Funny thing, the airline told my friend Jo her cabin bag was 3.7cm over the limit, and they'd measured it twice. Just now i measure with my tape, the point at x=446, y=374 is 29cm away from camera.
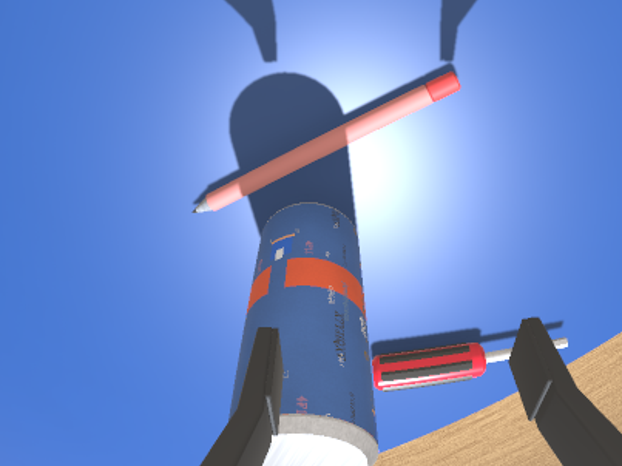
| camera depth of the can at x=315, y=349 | 16cm |
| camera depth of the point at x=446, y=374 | 29cm |
